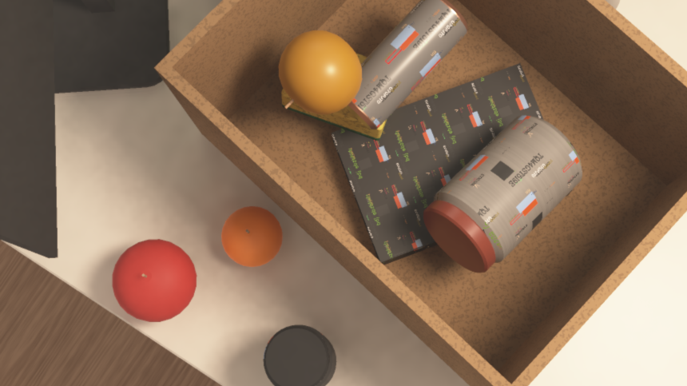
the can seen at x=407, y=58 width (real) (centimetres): 5.1
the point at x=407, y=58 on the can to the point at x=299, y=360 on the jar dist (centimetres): 29.3
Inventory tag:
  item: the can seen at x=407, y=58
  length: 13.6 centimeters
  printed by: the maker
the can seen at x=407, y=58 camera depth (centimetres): 93.4
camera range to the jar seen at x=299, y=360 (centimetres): 92.2
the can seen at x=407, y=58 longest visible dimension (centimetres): 13.6
